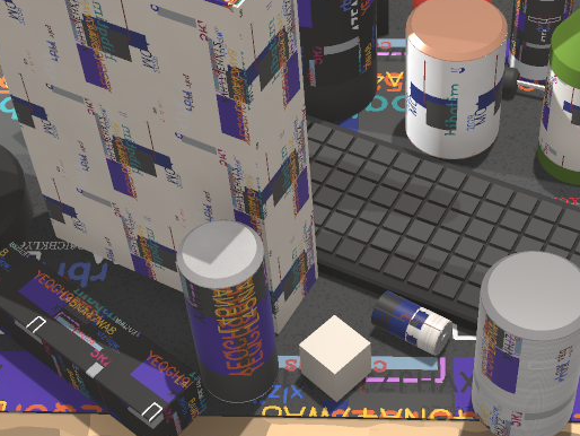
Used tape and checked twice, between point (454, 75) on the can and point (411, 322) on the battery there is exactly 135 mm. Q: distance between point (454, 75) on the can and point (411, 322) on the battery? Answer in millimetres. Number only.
135
